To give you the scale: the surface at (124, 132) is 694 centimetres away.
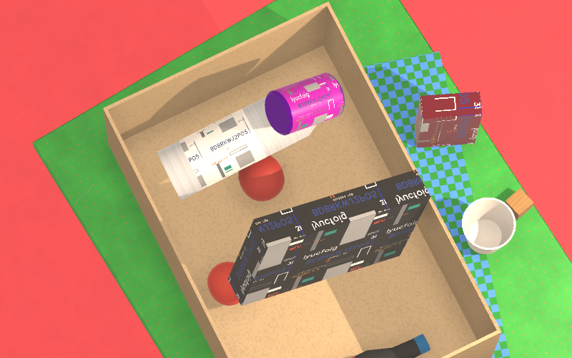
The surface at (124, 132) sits 694 centimetres from the camera.
